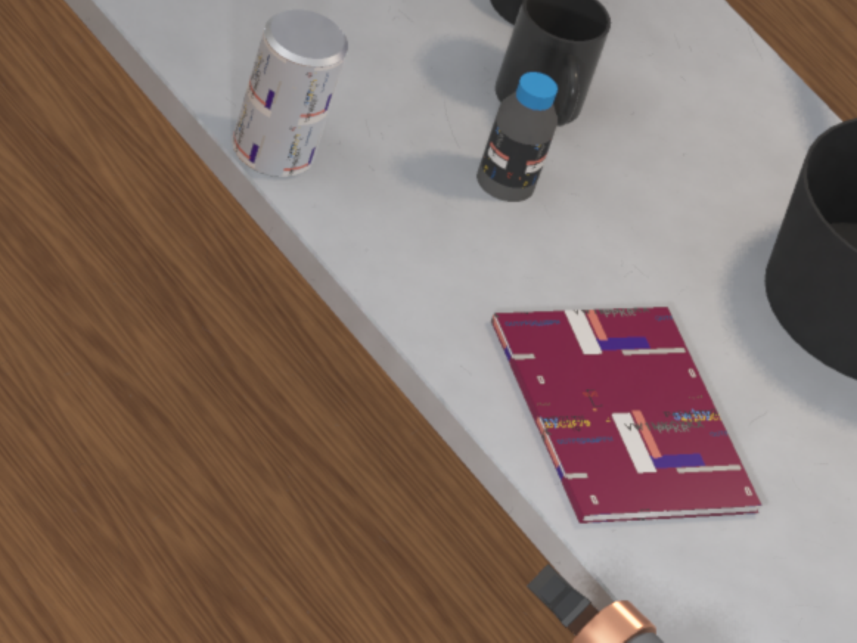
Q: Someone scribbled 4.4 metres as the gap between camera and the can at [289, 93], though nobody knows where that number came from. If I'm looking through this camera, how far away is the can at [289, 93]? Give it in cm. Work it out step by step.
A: True size ≈ 13.4 cm
Endpoints: (266, 174), (314, 12)
Size in the image = √((314 - 266)² + (174 - 12)²) = 169 px
Focal length ≈ 4950 px
Distance = focal length × true size / size in the image = 4950 × 13.4 / 169 = 392.5 cm
